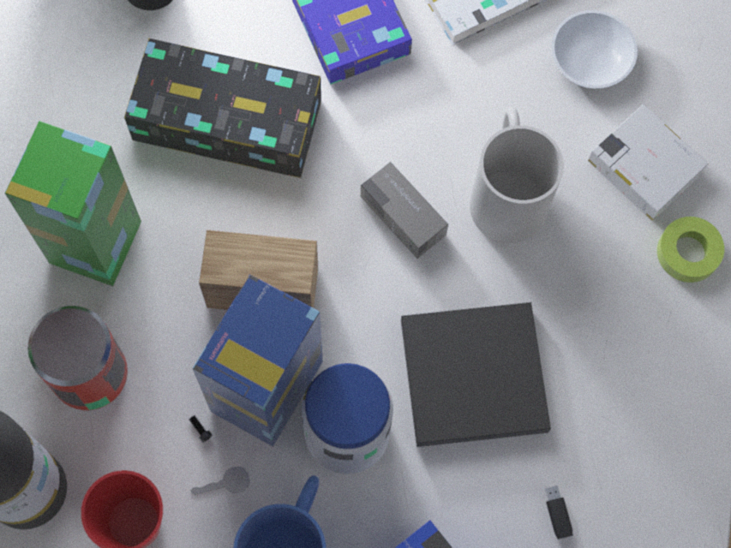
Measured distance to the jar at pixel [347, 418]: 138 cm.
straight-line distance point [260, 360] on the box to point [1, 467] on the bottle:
25 cm.
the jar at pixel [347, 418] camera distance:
138 cm.
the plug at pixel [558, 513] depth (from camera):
149 cm.
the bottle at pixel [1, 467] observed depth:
127 cm.
